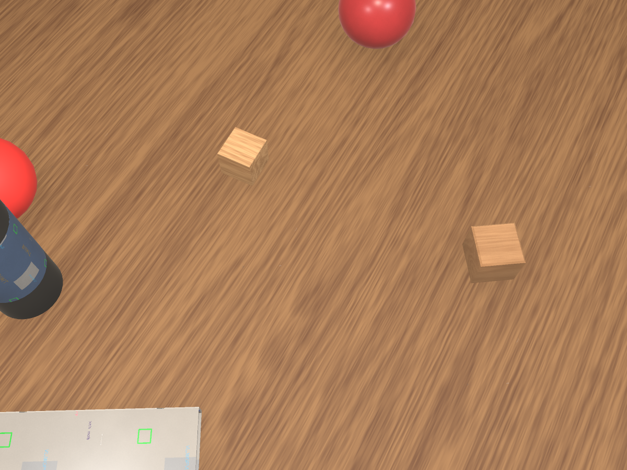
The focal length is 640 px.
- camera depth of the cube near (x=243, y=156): 23 in
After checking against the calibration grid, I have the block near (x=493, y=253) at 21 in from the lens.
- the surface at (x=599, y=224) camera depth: 23 in
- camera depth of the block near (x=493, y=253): 21 in
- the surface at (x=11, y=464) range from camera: 19 in
